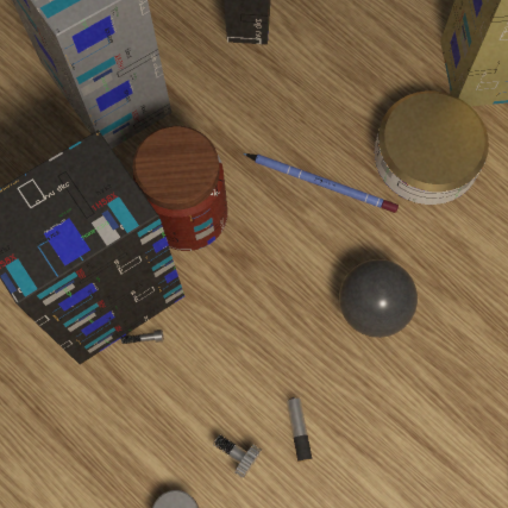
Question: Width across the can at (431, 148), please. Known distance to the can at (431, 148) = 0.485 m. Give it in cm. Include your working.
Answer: Distance from the camera = 48.5 cm (your figure)
Edge pixels: (380, 123), (478, 172)
Span in pixels = √((478 - 380)² + (172 - 123)²) = 110 px
Focal length ≈ 850 px
Physical span = distance from the camera × span in pixels / focal length = 48.5 × 110 / 850 = 6.3 cm
